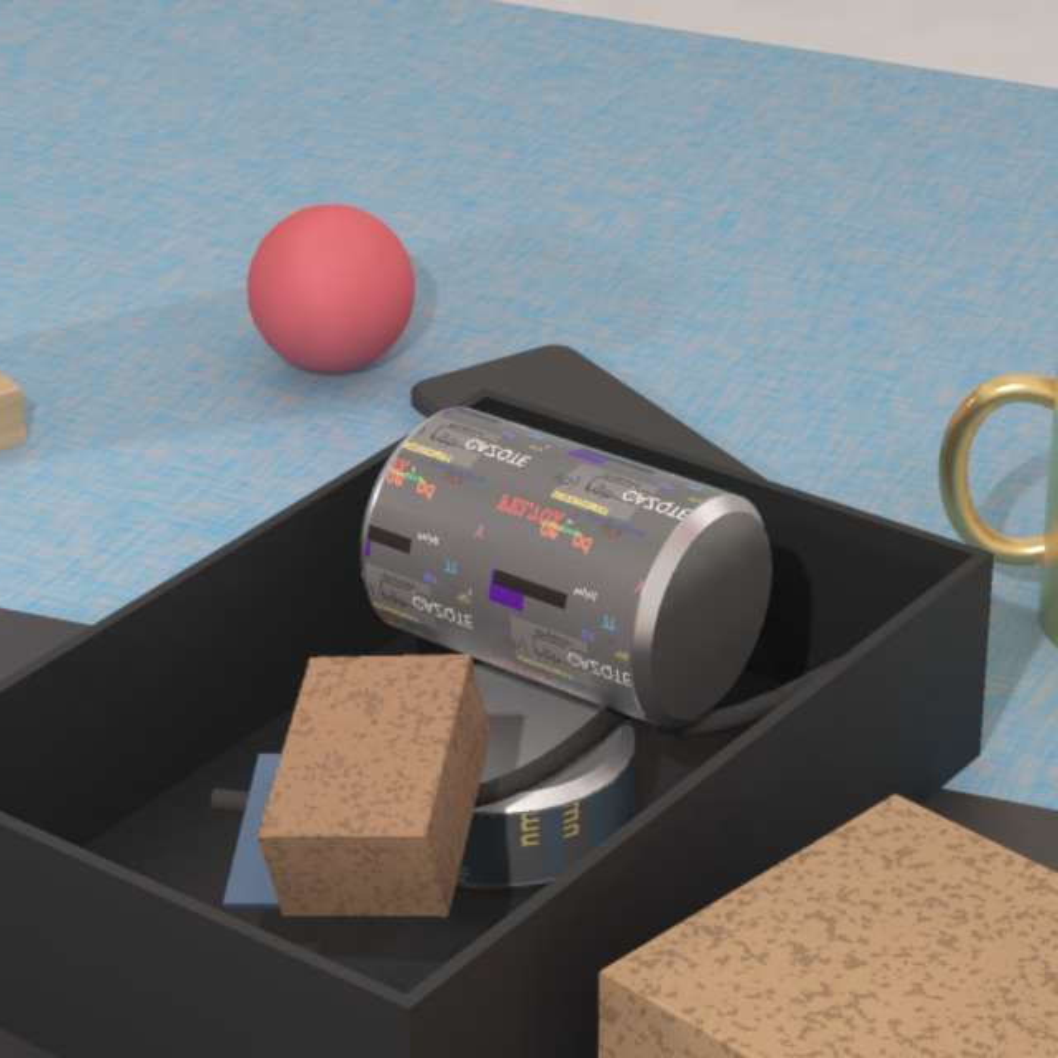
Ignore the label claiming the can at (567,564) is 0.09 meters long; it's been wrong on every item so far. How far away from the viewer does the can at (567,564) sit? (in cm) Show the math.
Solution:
Real size ≈ 12.7 cm
Edges: (369, 500), (760, 631)
Size in pixels = sqrt((760 - 369)^2 + (631 - 500)^2) = 412 px
Focal length ≈ 3580 px
Distance from the camera = focal length * real size / size in pixels = 3580 * 12.7 / 412 = 110.4 cm
